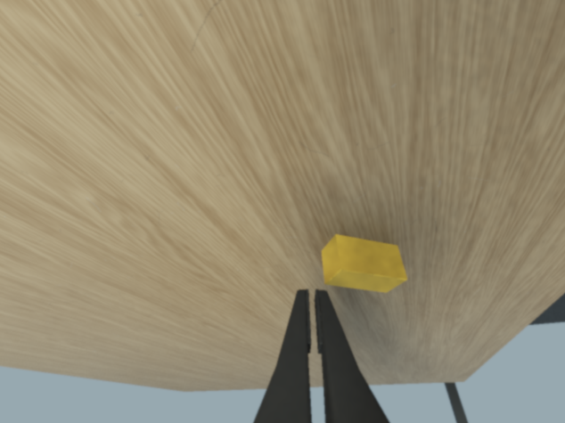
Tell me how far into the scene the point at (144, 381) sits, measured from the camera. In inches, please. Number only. 32
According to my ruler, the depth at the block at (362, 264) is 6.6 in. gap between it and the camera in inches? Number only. 6.6
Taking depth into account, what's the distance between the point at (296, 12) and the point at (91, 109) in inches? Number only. 3.4
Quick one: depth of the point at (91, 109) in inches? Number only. 4.2
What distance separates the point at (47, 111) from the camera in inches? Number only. 4.2
